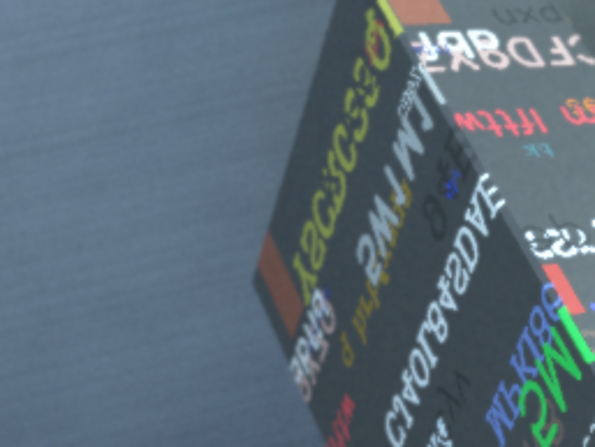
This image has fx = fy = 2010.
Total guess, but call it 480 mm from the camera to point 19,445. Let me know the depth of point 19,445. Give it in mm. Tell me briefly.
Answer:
Close to 421 mm.
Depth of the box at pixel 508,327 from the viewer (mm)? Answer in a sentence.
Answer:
The depth is 262 mm.
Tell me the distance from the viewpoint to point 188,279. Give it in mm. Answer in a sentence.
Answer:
It's roughly 394 mm from the lens.
